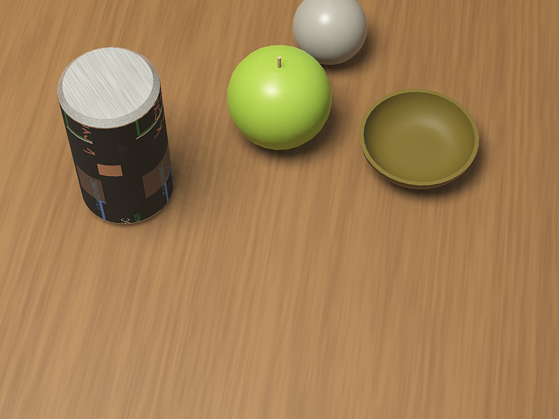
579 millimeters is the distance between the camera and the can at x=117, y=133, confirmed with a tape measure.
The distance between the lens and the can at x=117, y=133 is 579 millimeters.
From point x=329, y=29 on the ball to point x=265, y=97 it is 65 millimeters.
